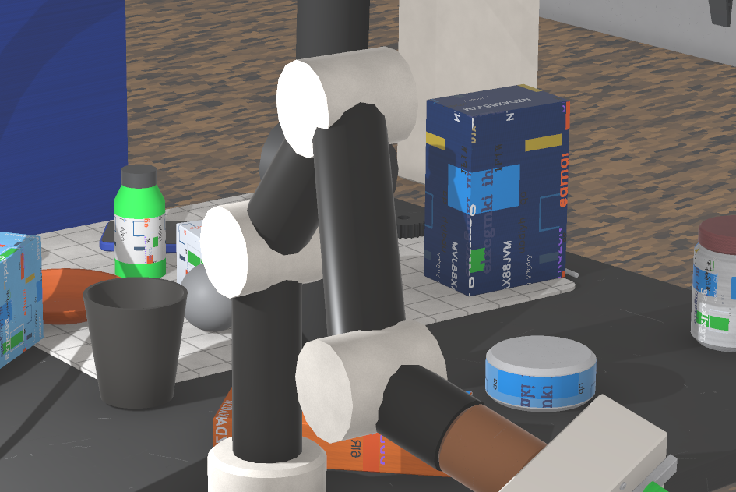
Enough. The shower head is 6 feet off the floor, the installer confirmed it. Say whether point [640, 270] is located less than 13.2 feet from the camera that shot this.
no
